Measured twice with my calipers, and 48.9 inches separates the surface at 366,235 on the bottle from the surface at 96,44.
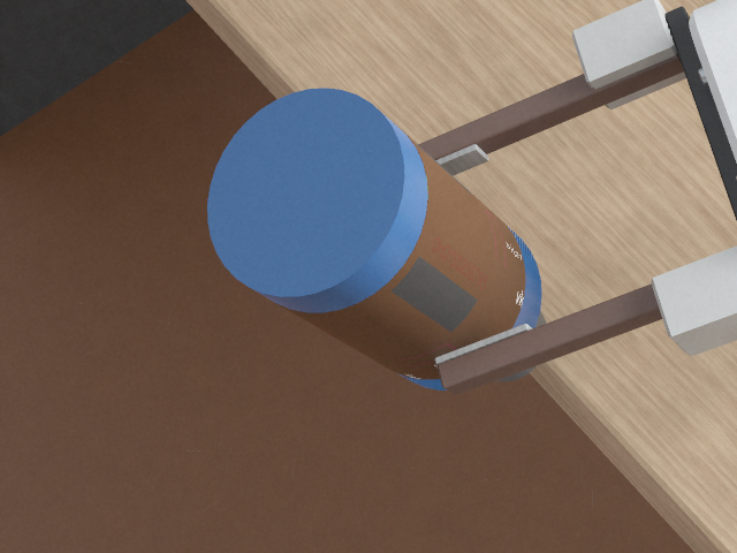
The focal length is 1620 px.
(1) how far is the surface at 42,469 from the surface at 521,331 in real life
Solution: 42.4 inches.
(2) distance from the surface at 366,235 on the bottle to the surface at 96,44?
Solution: 48.9 inches.
